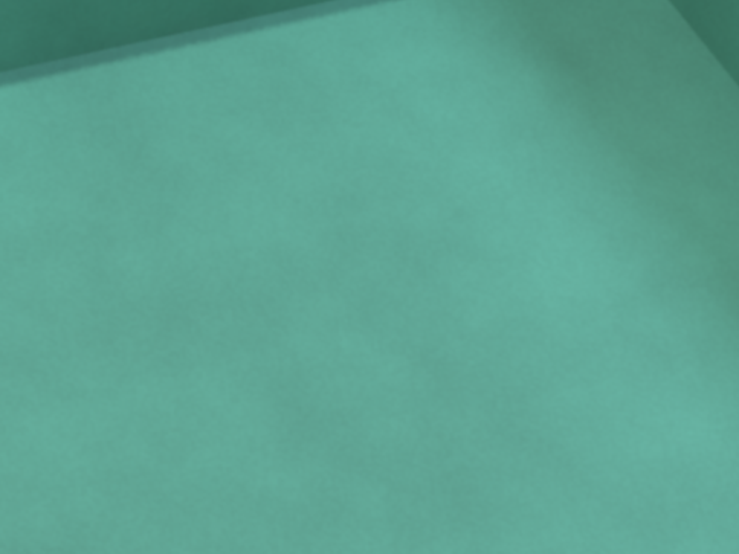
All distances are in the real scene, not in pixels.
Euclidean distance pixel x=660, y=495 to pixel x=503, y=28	0.106 m.
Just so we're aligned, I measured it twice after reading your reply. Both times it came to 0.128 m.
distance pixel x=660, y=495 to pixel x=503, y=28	0.128 m.
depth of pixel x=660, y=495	0.552 m.
